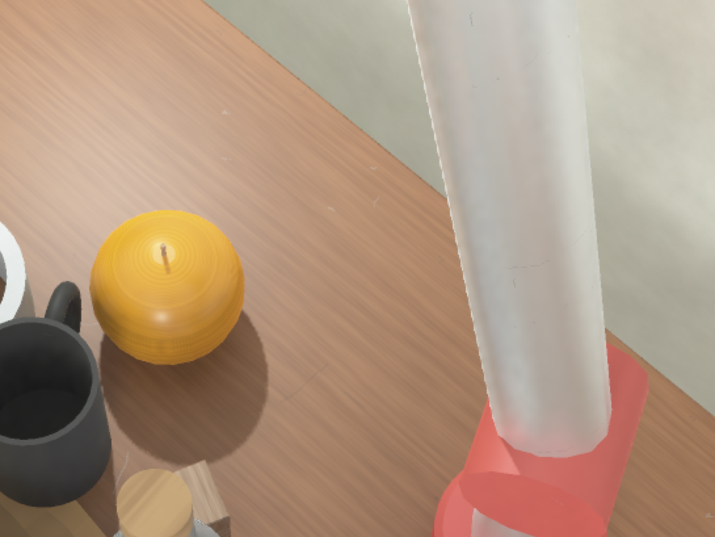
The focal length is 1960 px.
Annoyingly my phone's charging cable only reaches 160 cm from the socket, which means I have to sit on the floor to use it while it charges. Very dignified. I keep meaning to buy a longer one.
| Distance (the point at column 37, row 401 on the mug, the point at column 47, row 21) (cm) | 24.3 |
